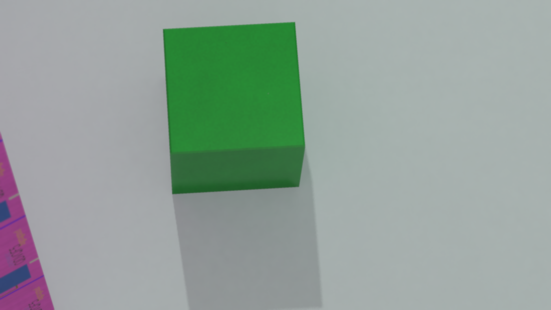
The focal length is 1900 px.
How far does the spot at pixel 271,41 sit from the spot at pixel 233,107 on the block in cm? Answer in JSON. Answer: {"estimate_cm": 2.5}
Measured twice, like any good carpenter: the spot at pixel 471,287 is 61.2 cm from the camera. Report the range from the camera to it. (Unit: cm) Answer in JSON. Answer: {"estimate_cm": 61.2}
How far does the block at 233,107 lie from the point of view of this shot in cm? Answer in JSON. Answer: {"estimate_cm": 58.5}
